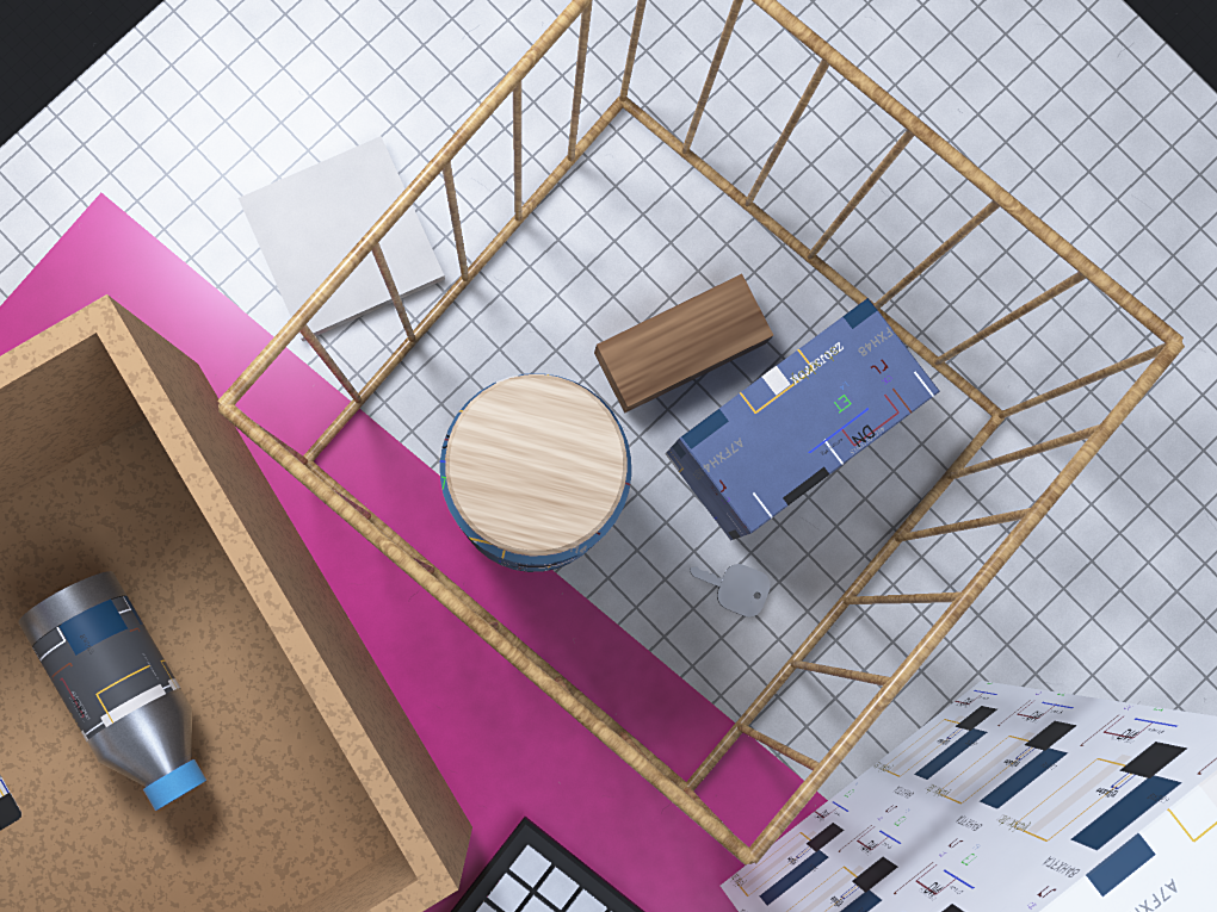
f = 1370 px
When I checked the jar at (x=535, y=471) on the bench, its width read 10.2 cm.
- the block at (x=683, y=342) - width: 4.7 cm
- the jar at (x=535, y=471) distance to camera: 73.2 cm
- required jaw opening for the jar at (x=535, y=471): 10.2 cm
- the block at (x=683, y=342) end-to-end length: 10.9 cm
